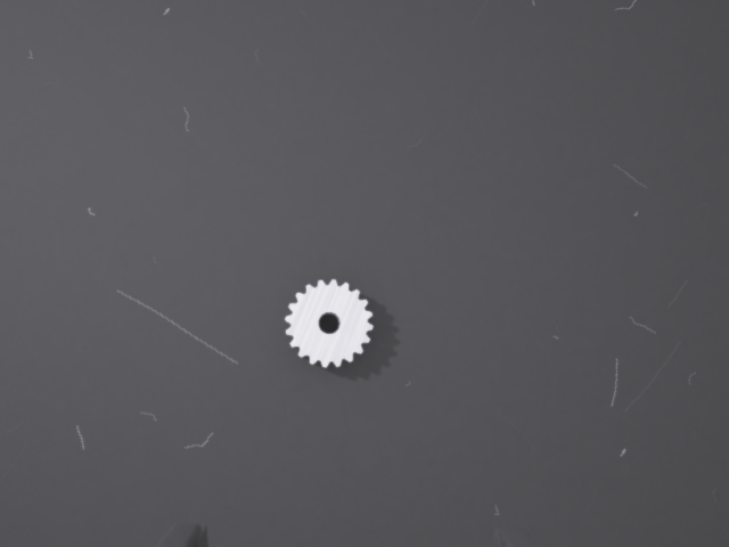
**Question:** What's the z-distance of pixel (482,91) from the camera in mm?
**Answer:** 248 millimeters

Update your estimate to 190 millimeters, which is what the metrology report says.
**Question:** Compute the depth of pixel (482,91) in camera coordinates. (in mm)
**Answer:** 190 millimeters

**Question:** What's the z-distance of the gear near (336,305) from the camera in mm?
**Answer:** 168 millimeters

